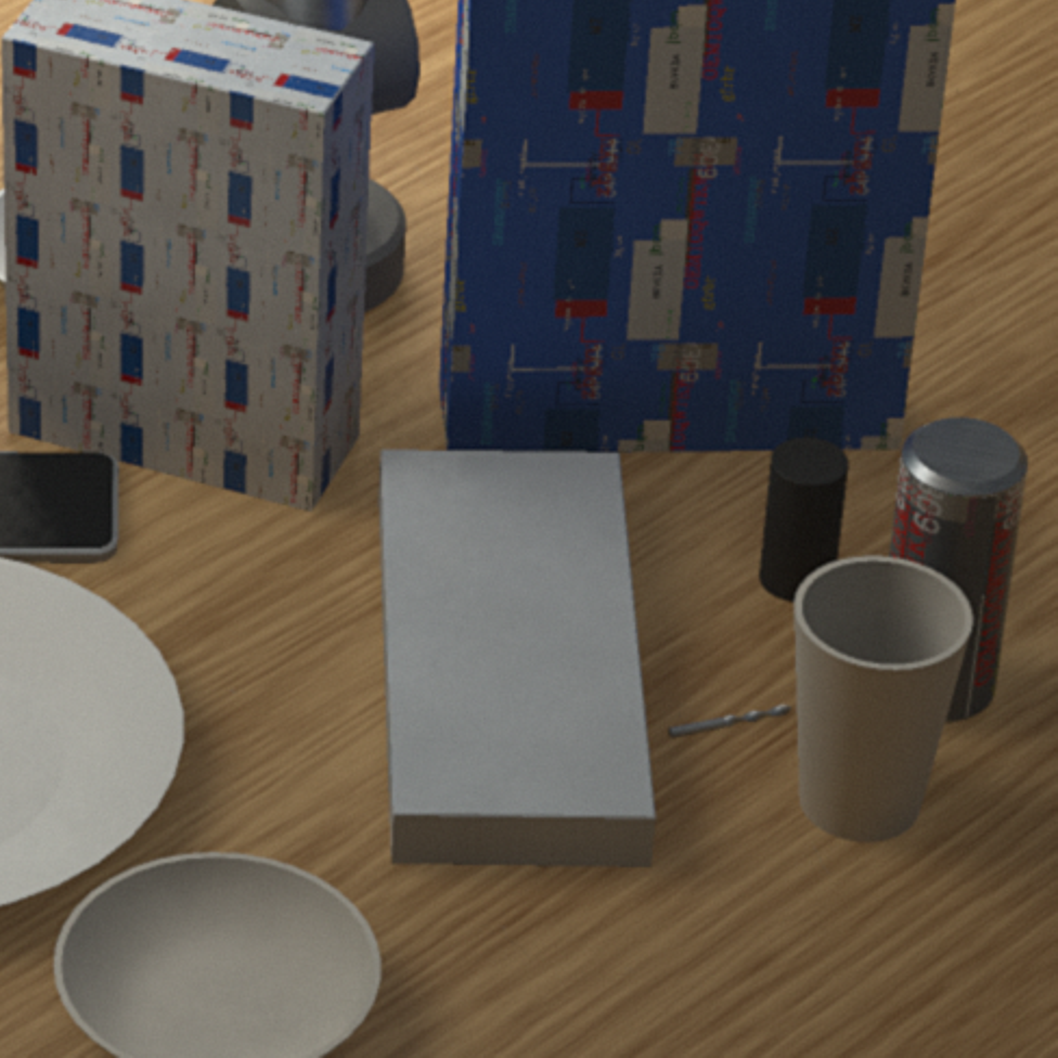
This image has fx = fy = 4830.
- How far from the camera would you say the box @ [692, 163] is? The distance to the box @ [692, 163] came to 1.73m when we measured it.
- It's 1.73m.
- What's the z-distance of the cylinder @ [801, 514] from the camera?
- It's 1.72m away.
